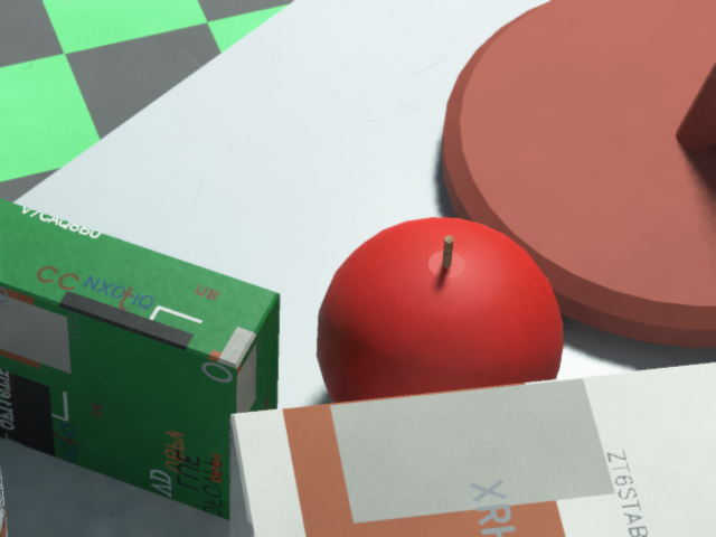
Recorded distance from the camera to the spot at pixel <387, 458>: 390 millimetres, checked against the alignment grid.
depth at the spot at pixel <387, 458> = 390 millimetres
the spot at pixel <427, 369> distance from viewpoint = 497 millimetres
